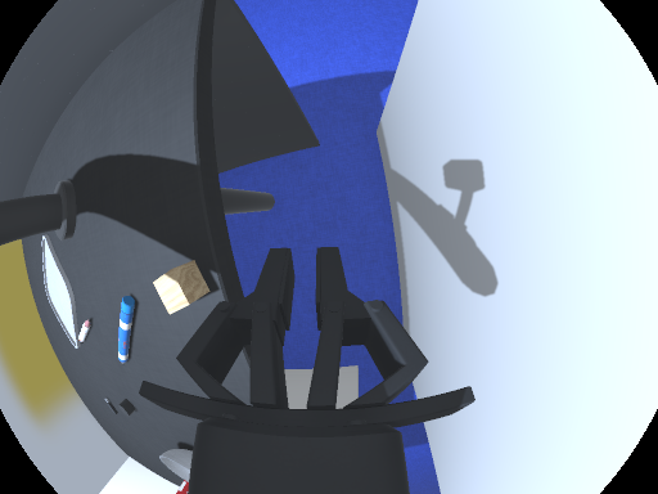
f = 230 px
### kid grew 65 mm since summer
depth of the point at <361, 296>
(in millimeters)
Somewhere near 1127 mm.

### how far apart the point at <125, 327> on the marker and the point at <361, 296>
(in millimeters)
It comes to 1044 mm.

